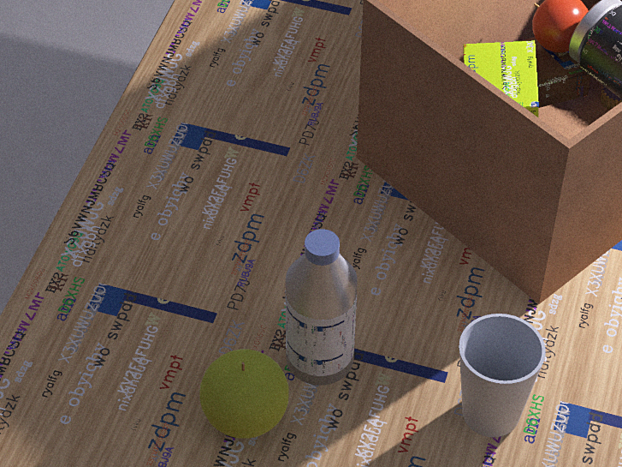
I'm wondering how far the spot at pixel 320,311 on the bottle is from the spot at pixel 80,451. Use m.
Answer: I get 0.25 m.
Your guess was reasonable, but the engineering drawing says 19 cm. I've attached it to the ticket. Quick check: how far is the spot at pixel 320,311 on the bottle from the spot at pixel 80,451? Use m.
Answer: That's given as 0.19 m.
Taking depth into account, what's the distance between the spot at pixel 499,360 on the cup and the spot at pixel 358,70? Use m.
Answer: I get 0.33 m.
